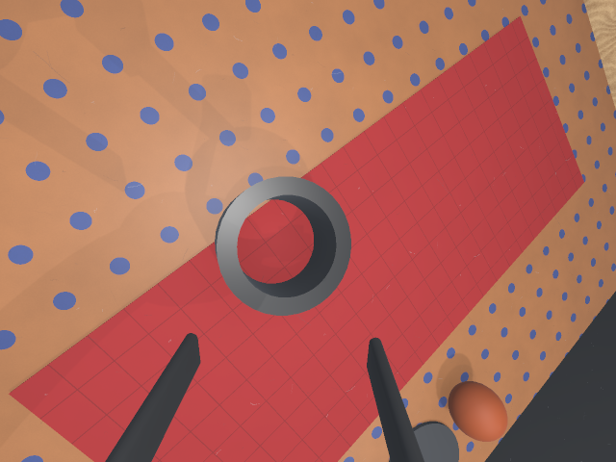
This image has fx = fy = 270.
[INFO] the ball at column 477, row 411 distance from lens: 28 cm
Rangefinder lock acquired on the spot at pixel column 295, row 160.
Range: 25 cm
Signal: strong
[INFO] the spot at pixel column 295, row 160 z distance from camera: 25 cm
